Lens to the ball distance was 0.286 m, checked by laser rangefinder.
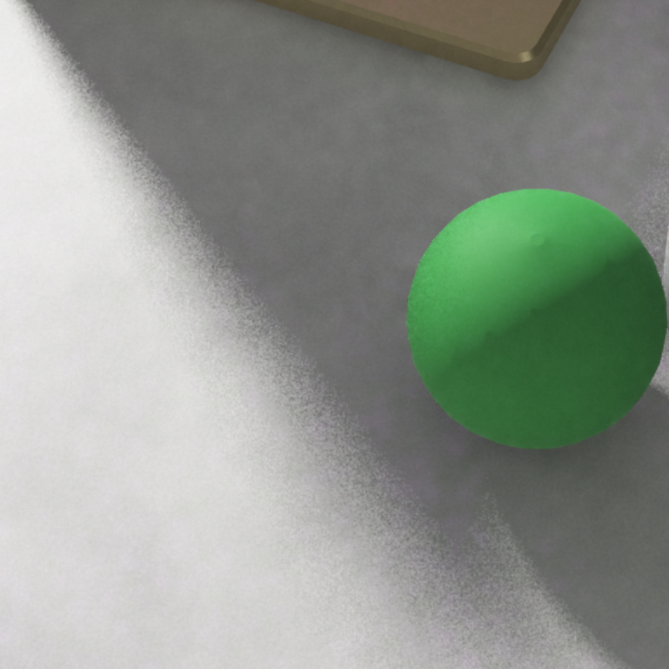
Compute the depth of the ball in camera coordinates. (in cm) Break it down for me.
Distance ≈ 28.6 cm (as stated)
So the depth is 28.6 cm.
